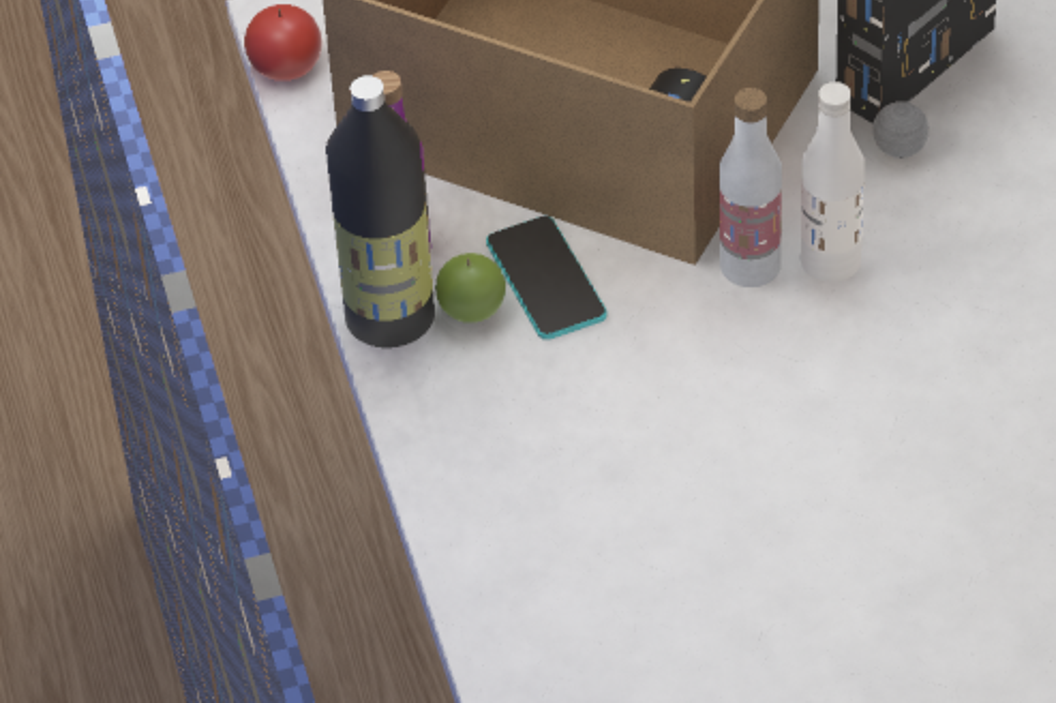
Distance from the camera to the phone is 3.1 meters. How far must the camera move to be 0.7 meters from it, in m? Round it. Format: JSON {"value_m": 2.4}
